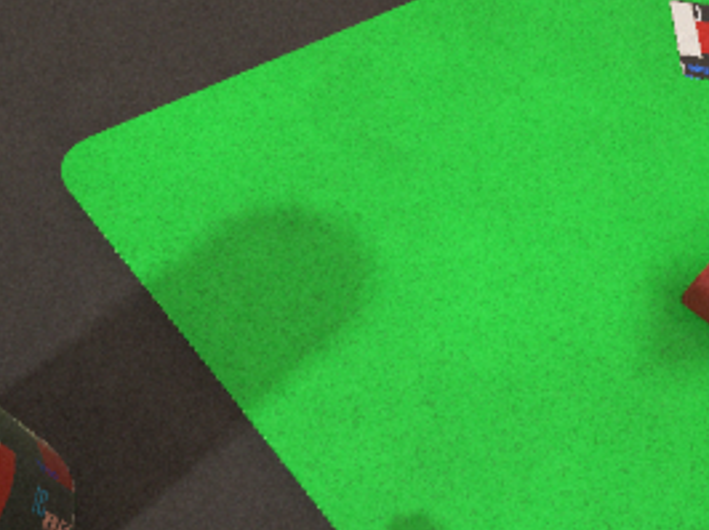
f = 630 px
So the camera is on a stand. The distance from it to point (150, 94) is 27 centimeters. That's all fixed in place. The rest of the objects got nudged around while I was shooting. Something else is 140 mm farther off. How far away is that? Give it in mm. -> That would be 410 mm.
